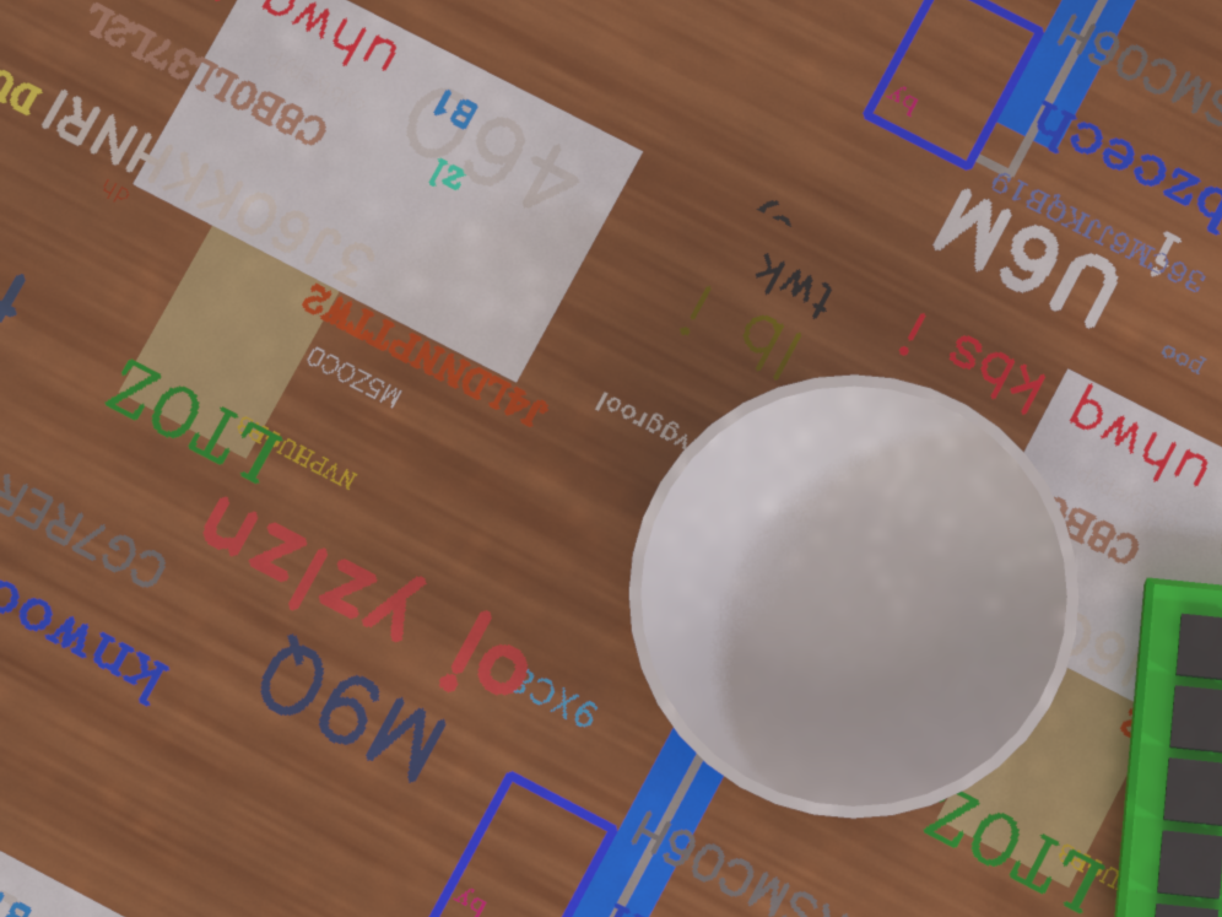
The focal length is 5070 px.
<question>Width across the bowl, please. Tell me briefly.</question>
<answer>Width-wise, the bowl comes in at 0.11 meters.</answer>
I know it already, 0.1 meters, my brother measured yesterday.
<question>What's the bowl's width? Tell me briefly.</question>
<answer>The span of the bowl from edge to edge is 0.1 meters.</answer>
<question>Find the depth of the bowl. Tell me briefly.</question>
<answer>Measured from the camera, the bowl is 1.16 meters away.</answer>
